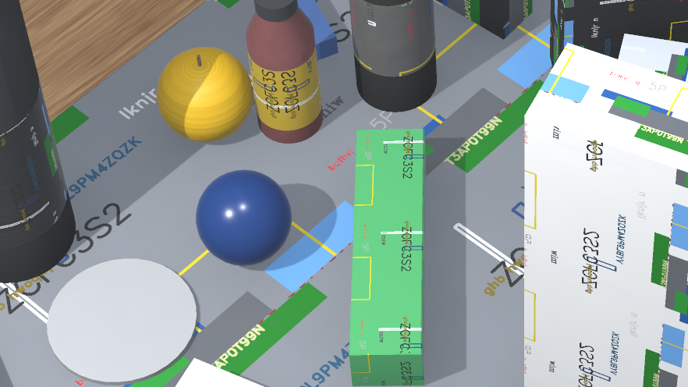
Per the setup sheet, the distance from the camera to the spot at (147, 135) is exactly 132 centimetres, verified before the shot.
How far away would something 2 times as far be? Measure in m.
2.64 metres.

